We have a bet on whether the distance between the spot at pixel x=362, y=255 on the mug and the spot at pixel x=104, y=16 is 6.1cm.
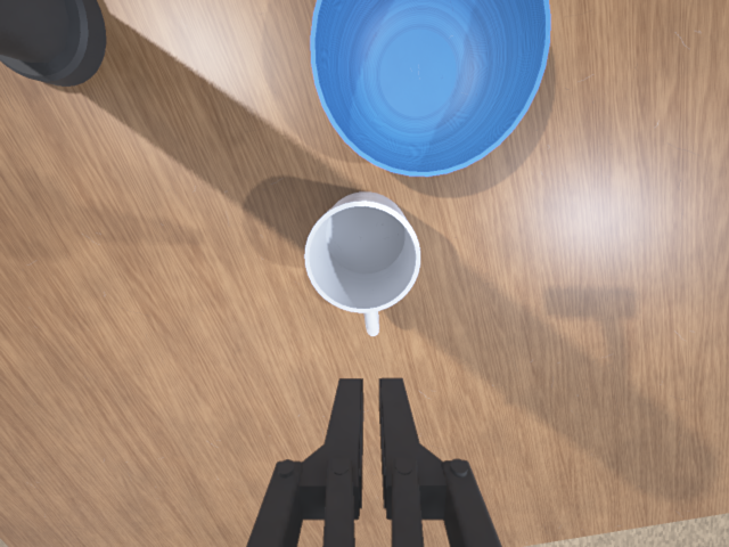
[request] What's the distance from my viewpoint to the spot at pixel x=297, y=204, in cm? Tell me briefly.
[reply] Close to 29cm.
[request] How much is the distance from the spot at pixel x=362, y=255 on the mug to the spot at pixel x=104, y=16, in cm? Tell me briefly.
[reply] Roughly 28.1cm.
